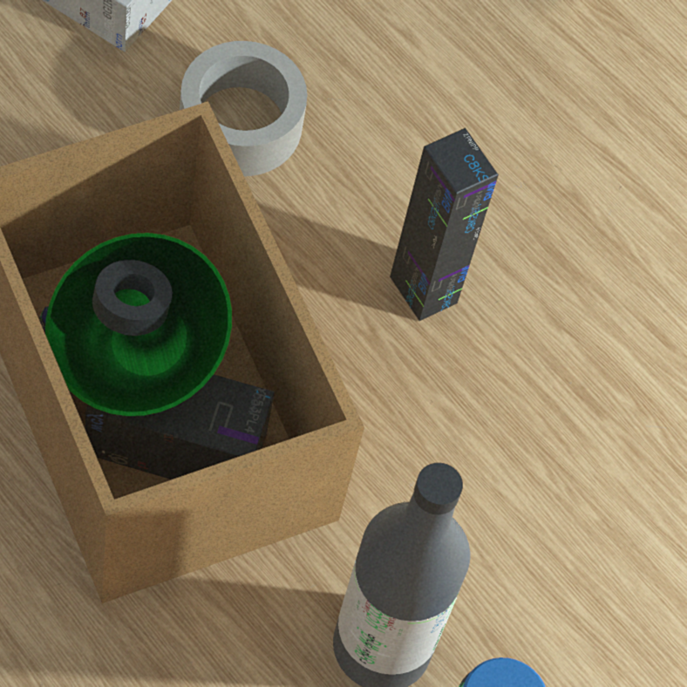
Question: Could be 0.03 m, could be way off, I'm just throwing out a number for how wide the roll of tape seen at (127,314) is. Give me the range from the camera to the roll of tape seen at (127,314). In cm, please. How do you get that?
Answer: Physical size: about 5.7 cm
Opposite edges: (95, 288), (168, 306)
Size in pixels = sqrt((168 - 95)^2 + (306 - 288)^2) = 75 px
Focal length: about 2320 px
Distance = focal length * physical size / size in pixels = 2320 * 5.7 / 75 = 176.3 cm
